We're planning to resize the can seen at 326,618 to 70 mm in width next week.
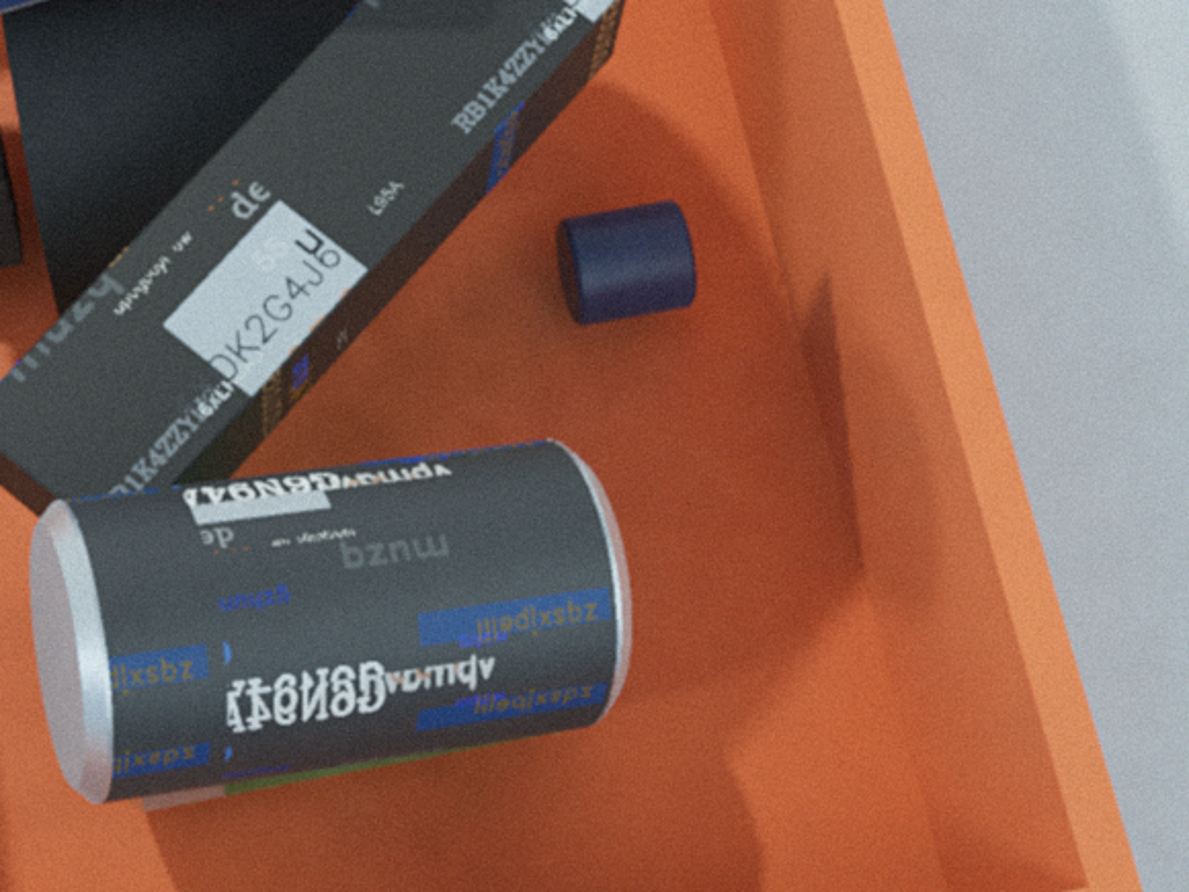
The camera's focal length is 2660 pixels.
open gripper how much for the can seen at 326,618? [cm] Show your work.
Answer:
Depth ≈ 57.6 cm
Edges: (311, 470), (353, 762)
Size in the image = sqrt((353 - 311)^2 + (762 - 470)^2) = 295 px
Real size = depth * size in the image / focal length = 57.6 * 295 / 2660 = 6.4 cm
